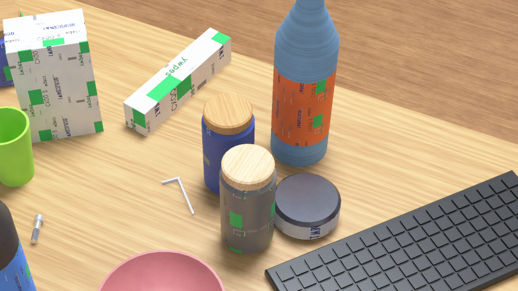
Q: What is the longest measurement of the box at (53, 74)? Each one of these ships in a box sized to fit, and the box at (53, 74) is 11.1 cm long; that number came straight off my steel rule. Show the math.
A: True span: about 11.1 cm (from the question)
There's nothing to calculate: the length is 11.1 cm.
